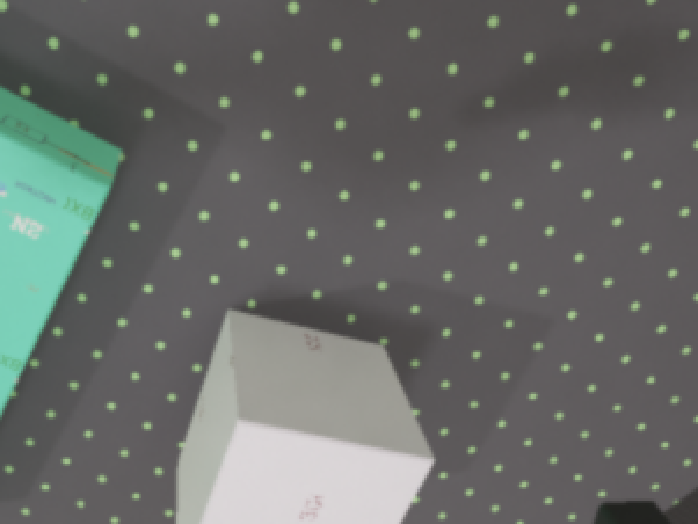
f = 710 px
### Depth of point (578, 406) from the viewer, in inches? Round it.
12

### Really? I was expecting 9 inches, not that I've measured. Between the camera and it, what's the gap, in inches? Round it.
12

